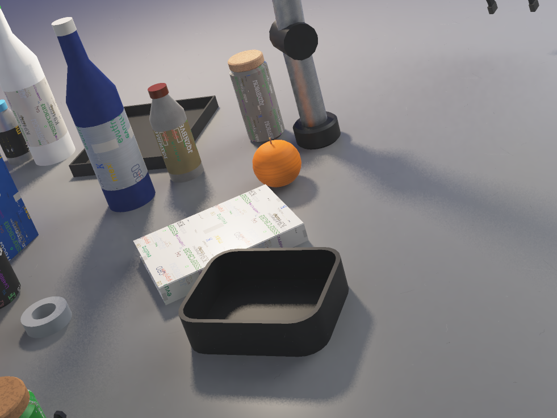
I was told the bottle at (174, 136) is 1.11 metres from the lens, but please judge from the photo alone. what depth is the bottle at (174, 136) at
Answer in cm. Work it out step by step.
True size ≈ 5.6 cm
Edge pixels: (155, 138), (189, 126)
Size in the image = √((189 - 155)² + (138 - 126)²) = 36 px
Focal length ≈ 830 px
Distance from the camera = focal length × true size / size in the image = 830 × 5.6 / 36 = 129.1 cm
